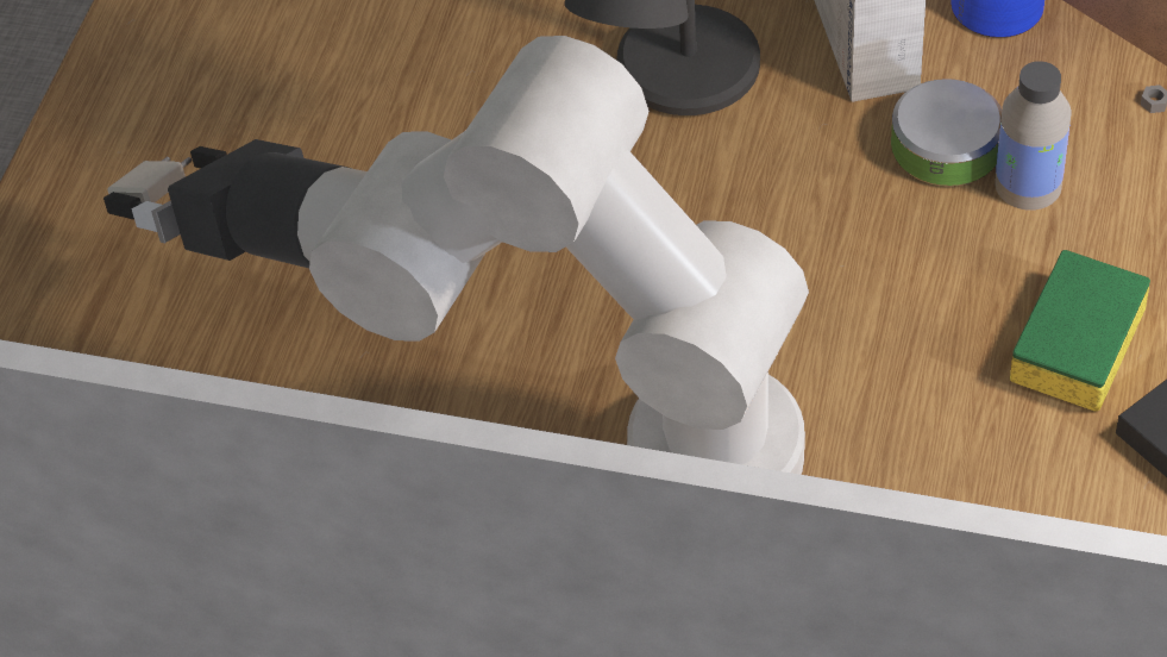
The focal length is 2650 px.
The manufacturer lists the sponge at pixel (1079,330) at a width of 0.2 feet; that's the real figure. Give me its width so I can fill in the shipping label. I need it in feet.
0.2
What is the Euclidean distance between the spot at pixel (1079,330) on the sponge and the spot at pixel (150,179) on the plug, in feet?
1.9
